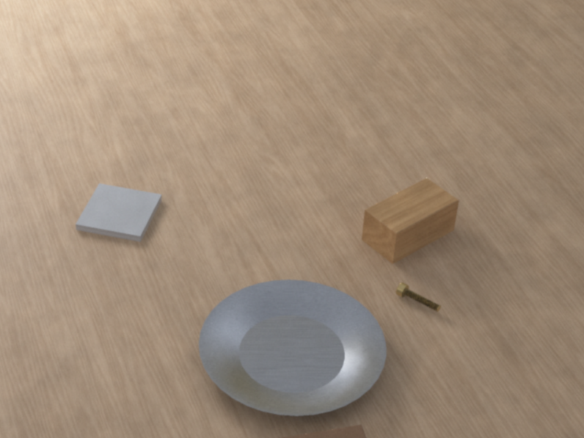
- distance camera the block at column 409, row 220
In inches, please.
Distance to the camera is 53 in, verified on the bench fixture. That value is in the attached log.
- 53 in
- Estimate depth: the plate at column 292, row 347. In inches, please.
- roughly 49 in
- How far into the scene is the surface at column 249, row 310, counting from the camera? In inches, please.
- roughly 50.3 in
